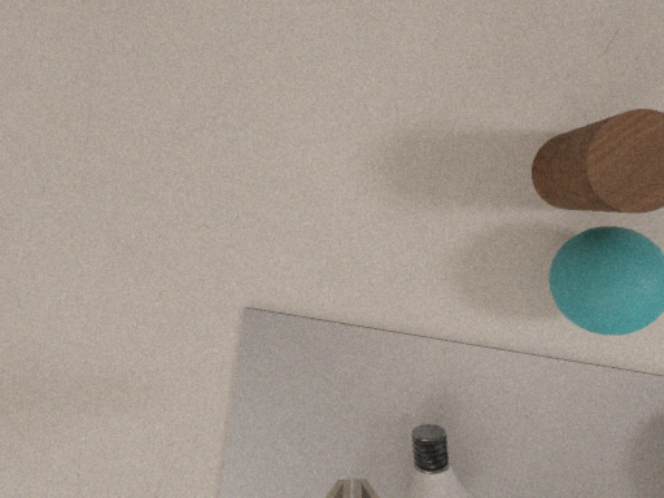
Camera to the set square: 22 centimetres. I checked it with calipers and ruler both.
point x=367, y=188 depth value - 21 centimetres
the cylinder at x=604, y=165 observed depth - 15 centimetres
